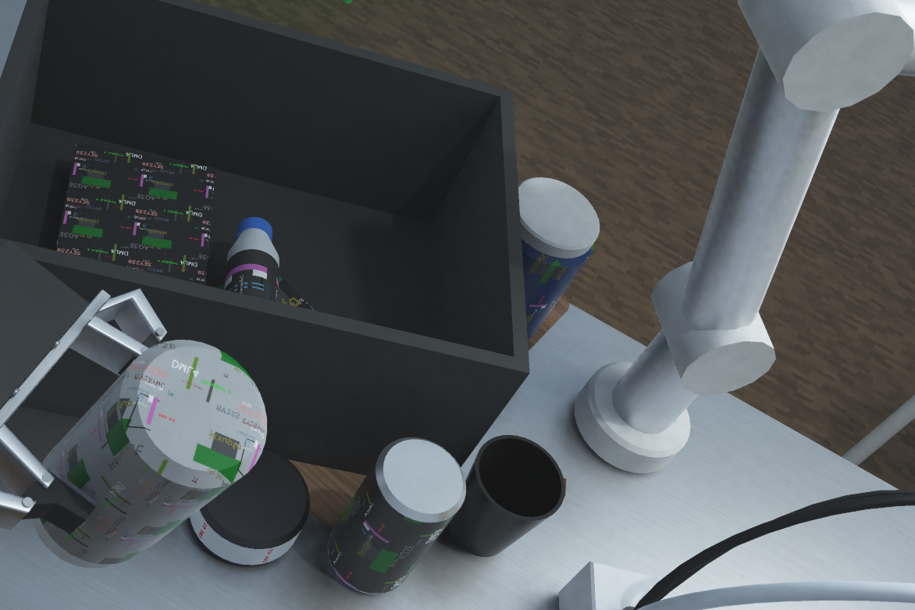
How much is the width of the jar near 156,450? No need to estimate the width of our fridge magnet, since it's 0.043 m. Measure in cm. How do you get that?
Distance ≈ 56.4 cm
Edge pixels: (93, 405), (197, 510)
Apparent size = sqrt((197 - 93)^2 + (510 - 405)^2) = 148 px
Focal length ≈ 1230 px
True size = distance * apparent size / focal length = 56.4 * 148 / 1230 = 6.8 cm
